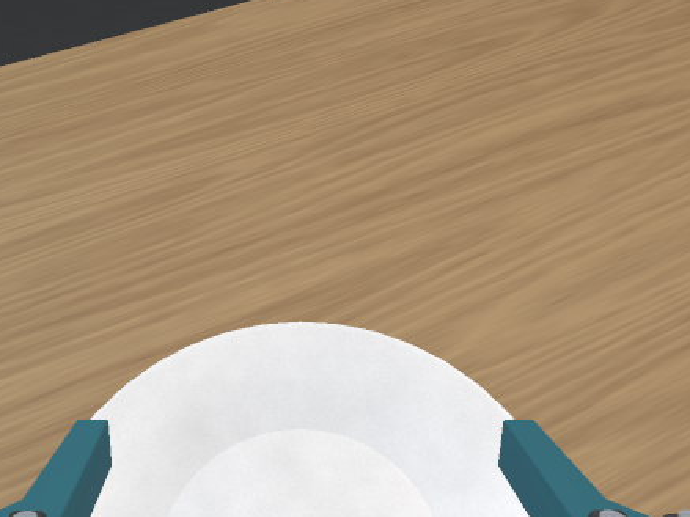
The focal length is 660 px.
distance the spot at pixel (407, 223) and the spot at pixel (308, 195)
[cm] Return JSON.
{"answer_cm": 5.3}
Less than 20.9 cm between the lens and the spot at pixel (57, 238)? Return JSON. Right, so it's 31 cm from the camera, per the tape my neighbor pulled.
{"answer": false}
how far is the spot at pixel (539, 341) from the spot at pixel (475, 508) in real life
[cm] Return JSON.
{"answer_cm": 8.5}
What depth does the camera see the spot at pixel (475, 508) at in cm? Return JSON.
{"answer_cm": 21.2}
